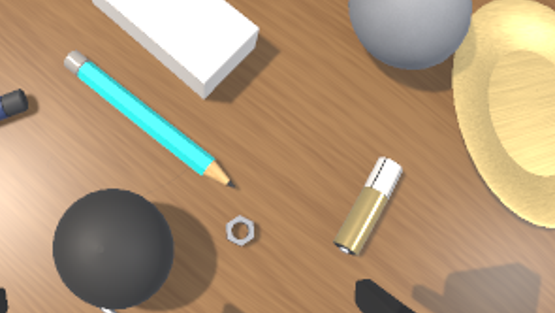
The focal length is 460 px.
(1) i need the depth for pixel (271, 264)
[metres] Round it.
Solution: 0.23
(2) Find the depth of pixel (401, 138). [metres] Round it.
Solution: 0.25
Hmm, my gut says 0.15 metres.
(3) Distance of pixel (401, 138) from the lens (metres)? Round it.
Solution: 0.25
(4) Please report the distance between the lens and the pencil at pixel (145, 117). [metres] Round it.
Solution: 0.22
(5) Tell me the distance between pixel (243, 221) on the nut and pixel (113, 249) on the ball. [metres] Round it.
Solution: 0.07
